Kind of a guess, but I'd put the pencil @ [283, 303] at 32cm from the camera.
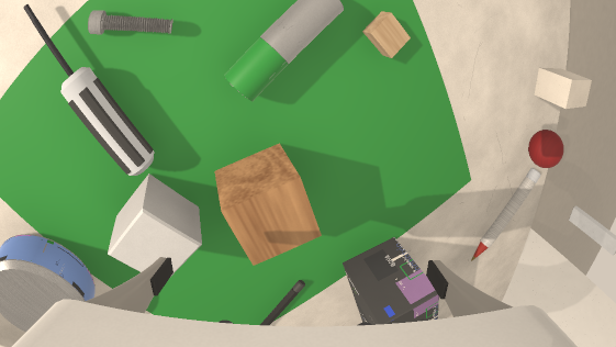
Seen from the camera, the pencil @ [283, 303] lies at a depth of 27cm.
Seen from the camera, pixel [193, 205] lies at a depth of 20cm.
